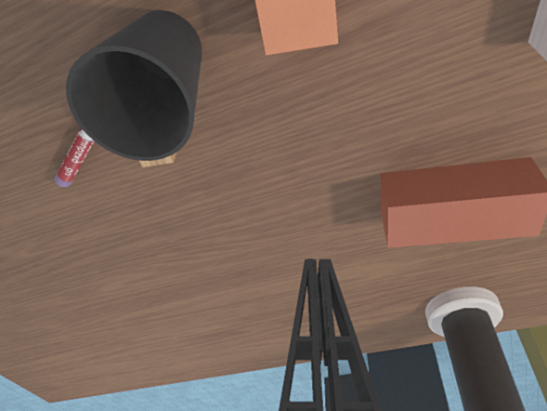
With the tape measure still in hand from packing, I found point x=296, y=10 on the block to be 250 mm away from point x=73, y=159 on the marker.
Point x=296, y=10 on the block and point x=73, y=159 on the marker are 250 mm apart.
